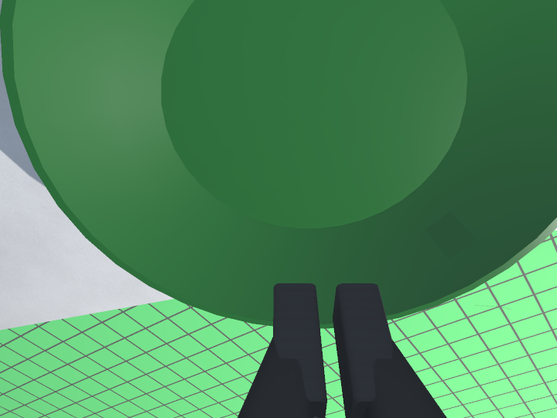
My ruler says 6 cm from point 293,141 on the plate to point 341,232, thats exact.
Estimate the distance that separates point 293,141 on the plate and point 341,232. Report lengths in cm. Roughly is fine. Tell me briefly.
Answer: 6 cm, going by the figure you gave.
